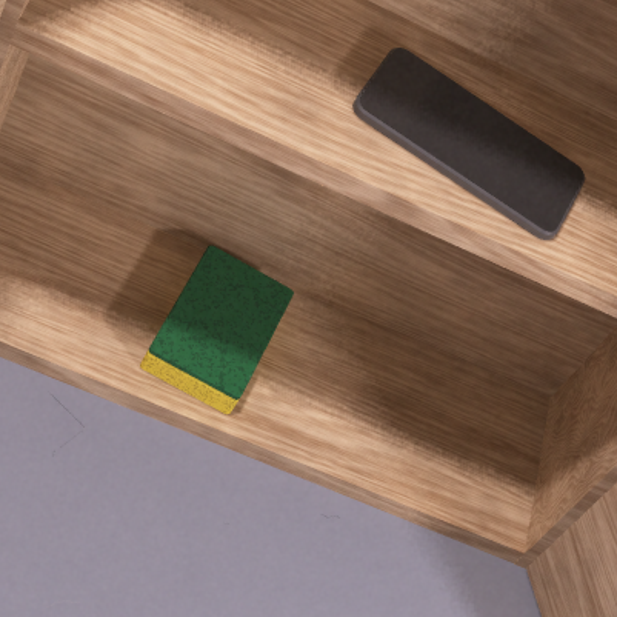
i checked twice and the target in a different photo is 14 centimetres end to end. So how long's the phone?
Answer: 14.8 centimetres.
